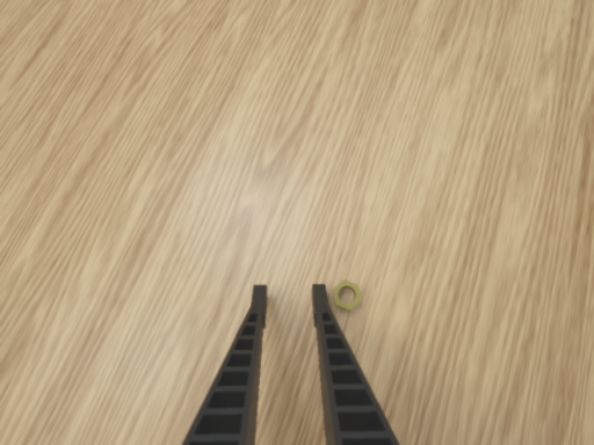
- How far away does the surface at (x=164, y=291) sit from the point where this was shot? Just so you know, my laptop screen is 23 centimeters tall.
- ~18 centimeters
